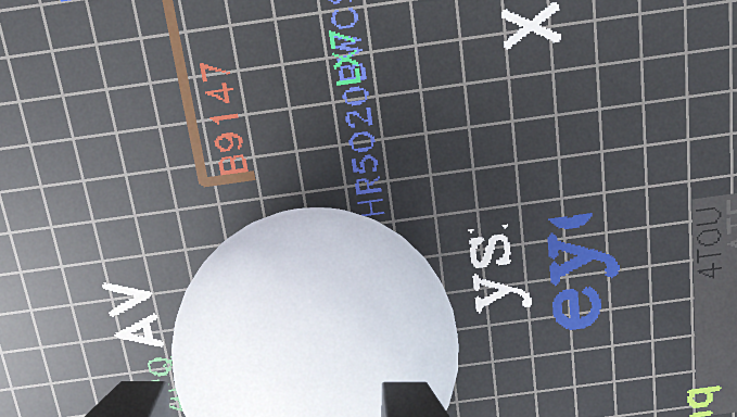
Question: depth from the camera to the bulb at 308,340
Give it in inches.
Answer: The camera is separated from the bulb at 308,340 by 5.6 inches.

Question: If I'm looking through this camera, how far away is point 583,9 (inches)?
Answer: The z-distance from the camera to point 583,9 is 7.1 inches.

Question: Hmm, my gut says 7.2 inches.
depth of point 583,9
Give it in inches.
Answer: Along the camera's viewing axis, point 583,9 is 7.1 inches out.

